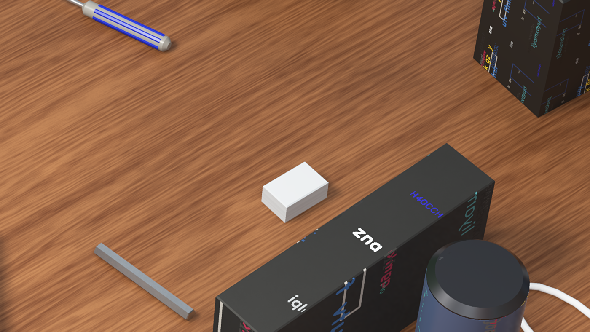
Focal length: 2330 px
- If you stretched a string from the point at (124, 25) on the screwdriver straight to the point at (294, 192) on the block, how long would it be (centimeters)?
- about 17.5 centimeters
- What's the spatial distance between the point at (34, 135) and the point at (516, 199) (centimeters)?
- about 29.3 centimeters
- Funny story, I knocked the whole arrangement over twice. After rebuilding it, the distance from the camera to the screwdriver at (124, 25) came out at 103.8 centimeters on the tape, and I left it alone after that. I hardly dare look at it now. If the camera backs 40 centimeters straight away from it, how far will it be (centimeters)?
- 143.8 centimeters
